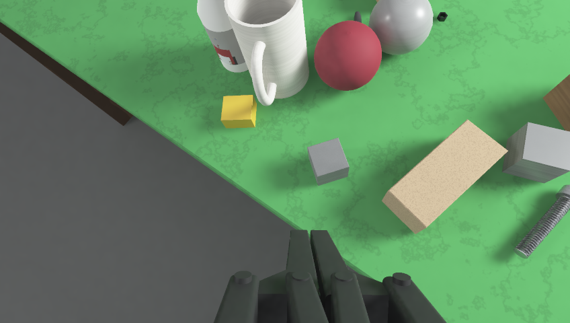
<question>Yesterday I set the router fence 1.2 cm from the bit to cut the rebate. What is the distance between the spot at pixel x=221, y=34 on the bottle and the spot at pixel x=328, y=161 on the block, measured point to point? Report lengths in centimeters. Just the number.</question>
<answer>17.5</answer>
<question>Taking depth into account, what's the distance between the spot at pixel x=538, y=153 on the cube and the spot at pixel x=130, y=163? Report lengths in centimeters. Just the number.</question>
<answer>115</answer>
